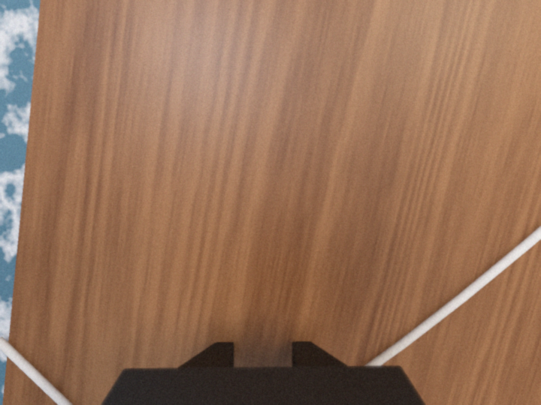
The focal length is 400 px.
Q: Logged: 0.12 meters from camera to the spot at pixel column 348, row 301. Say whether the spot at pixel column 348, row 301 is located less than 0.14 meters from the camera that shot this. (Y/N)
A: Y
